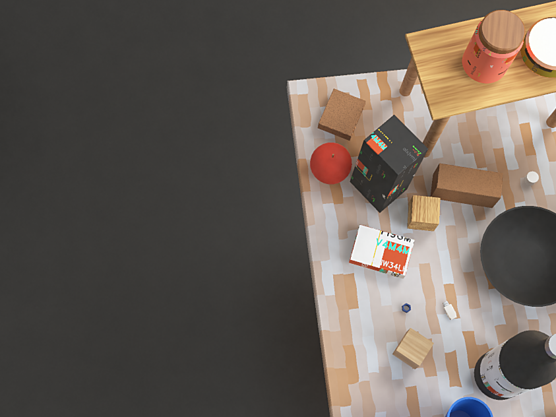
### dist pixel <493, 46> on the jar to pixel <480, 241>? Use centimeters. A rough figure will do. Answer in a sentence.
My estimate is 36 centimeters.

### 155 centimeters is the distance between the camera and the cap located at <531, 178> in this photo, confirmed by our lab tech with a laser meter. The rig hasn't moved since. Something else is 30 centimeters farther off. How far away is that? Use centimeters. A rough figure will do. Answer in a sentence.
It works out to 185 centimeters.

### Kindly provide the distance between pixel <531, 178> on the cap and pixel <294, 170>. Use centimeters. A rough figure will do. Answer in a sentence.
It comes to 77 centimeters.

